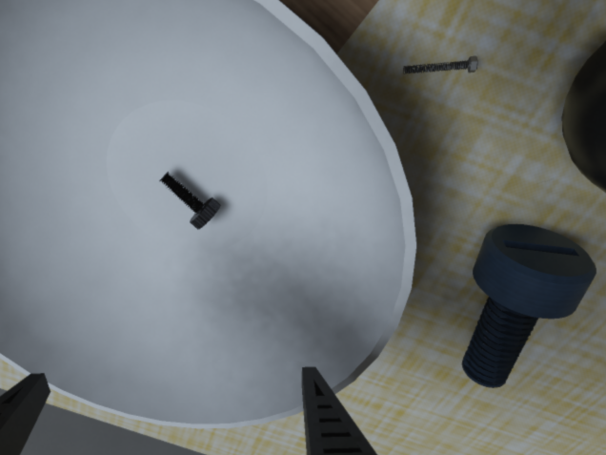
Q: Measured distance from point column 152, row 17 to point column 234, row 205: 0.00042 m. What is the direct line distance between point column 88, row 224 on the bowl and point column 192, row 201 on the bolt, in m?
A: I'd say 0.056 m.
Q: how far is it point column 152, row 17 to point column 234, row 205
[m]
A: 0.00042 m can't be right. It looks like about 0.079 m.
